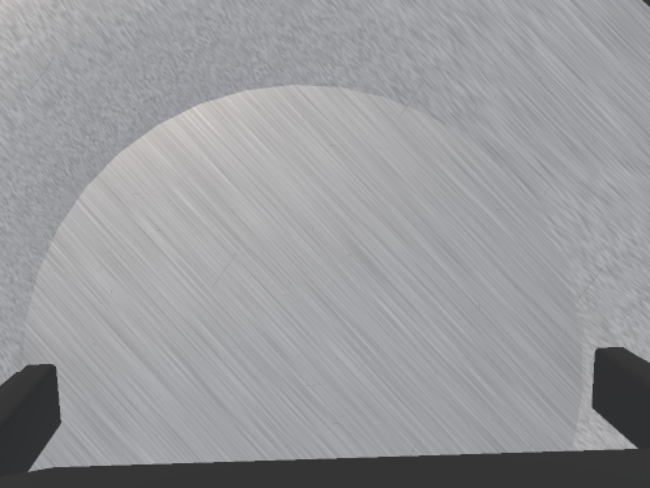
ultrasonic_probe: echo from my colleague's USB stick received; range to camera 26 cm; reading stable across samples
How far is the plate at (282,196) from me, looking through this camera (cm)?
around 17.8 cm
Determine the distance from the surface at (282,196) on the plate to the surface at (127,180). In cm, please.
around 3.8 cm
